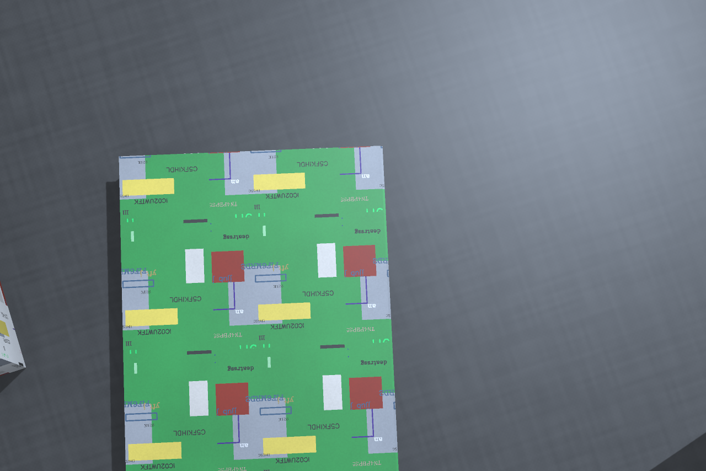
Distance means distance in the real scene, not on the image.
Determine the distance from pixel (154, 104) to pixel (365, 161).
10.7 centimetres

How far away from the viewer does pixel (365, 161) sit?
69.2 centimetres

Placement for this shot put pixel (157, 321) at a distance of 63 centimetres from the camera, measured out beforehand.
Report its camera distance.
63 centimetres

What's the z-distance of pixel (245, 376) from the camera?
62.7 centimetres

